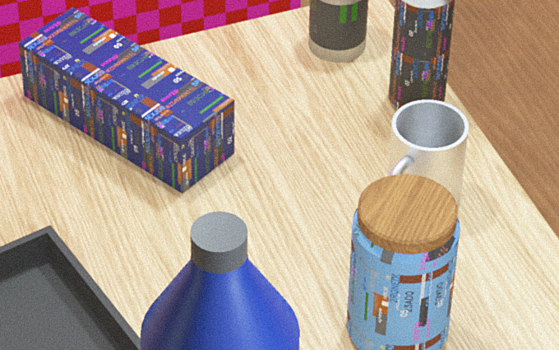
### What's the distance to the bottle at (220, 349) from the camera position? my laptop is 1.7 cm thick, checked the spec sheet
approx. 93.9 cm

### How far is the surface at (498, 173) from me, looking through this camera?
approx. 159.7 cm

